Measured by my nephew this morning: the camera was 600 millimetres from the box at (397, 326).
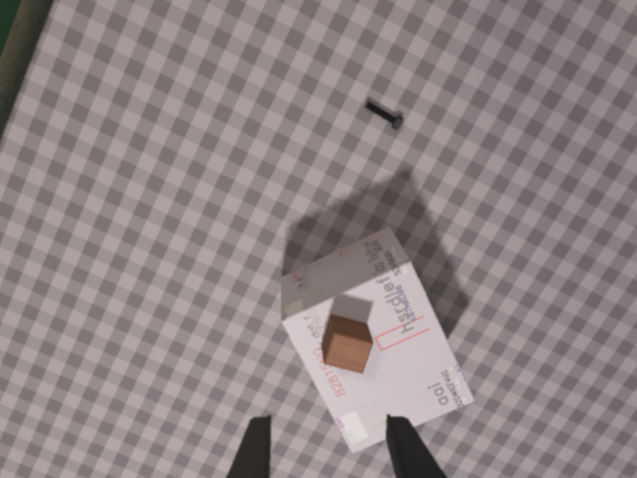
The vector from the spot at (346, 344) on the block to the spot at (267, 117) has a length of 254 millimetres.
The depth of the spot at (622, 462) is 800 millimetres.
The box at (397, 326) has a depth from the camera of 600 millimetres.
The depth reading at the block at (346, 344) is 554 millimetres.
